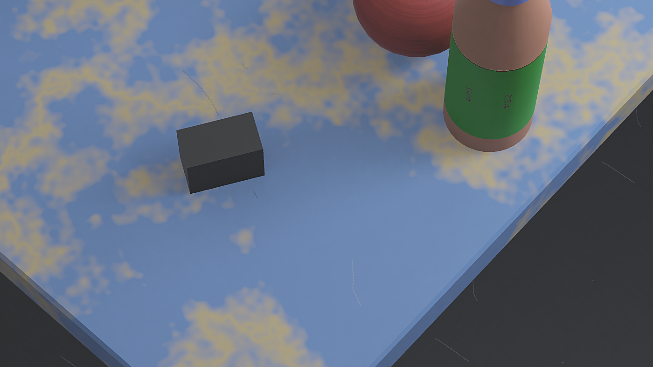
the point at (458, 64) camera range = 106.4 centimeters
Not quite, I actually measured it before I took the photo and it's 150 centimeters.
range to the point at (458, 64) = 150 centimeters
